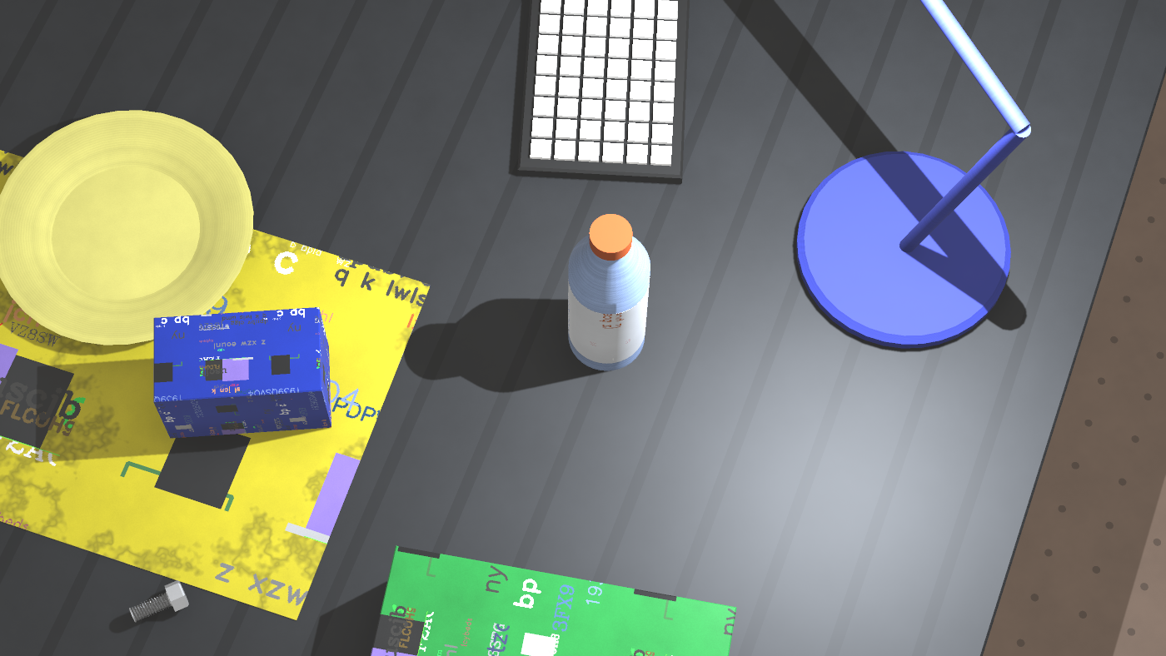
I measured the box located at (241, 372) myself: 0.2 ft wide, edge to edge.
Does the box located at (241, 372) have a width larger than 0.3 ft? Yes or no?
no

